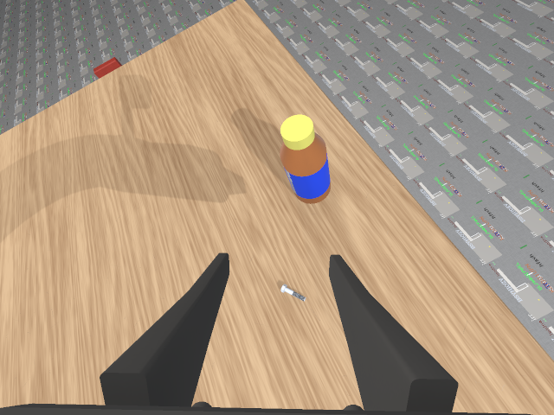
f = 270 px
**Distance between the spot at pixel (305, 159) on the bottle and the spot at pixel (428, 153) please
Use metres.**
0.993

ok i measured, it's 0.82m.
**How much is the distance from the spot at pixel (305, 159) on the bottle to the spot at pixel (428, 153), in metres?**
0.82

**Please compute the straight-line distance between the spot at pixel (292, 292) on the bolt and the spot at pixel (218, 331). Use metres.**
0.078

